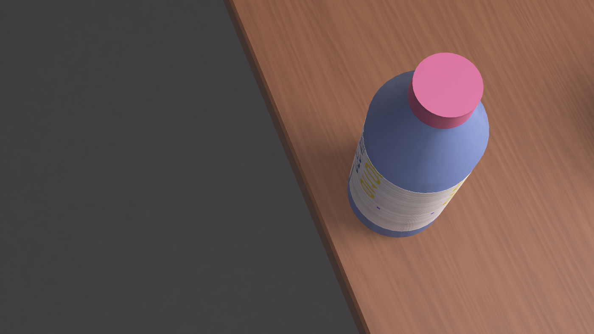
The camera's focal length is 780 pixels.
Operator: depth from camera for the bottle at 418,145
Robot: 35 centimetres
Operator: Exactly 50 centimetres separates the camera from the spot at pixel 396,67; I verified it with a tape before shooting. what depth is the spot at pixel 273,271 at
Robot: 125 centimetres
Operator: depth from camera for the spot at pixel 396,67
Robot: 50 centimetres
